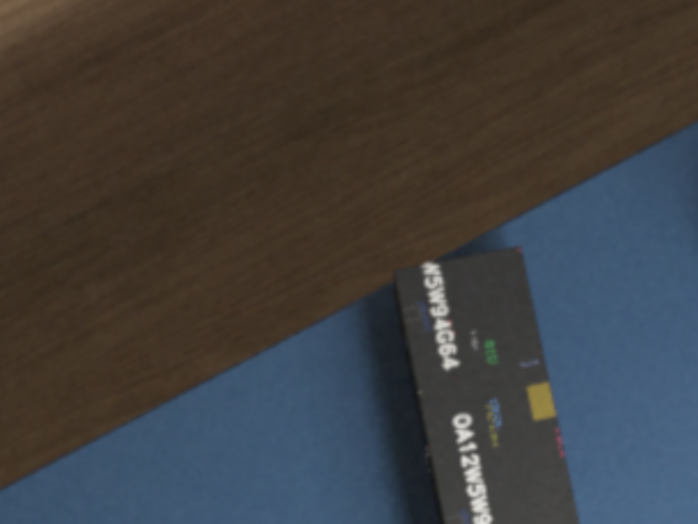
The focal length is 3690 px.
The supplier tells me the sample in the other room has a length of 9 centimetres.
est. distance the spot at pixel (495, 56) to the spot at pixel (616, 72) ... 10 centimetres.
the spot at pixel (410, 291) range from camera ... 203 centimetres.
